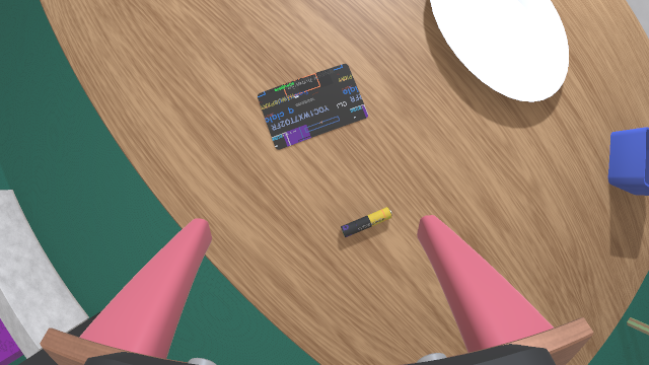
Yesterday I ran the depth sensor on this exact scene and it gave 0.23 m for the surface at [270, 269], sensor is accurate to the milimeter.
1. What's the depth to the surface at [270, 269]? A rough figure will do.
0.23 m
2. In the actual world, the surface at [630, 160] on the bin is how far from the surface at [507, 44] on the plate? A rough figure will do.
0.2 m
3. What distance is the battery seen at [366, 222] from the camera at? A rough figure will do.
0.22 m
